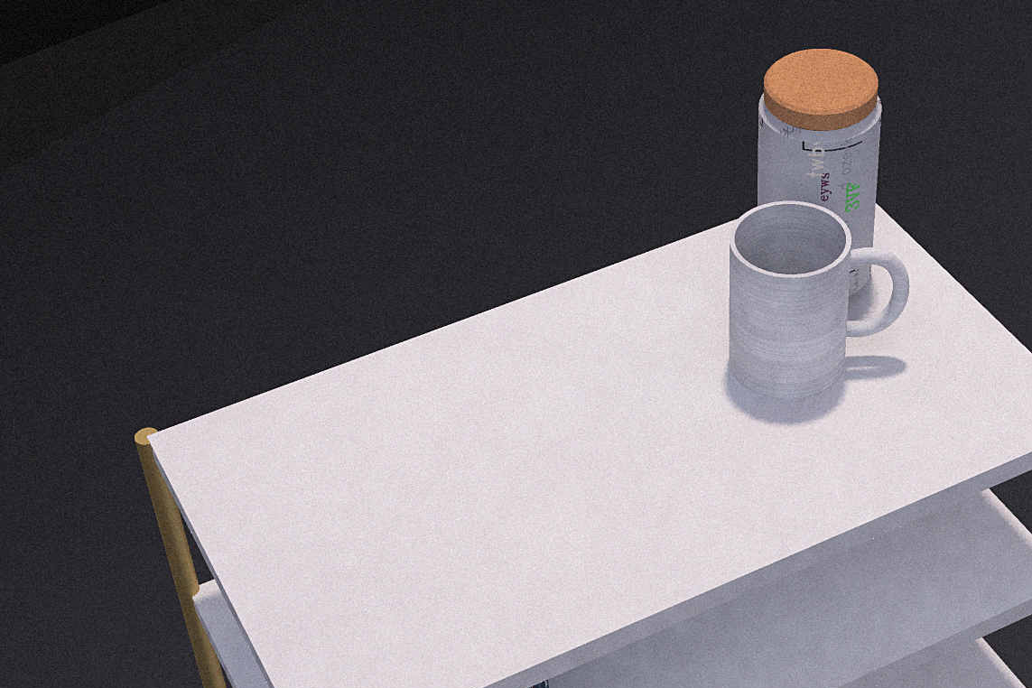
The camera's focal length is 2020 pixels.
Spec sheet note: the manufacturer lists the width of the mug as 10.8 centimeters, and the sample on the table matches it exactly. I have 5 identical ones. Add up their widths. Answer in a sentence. That would be 54 centimeters.
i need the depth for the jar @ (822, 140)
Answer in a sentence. It's 118.5 centimeters away.
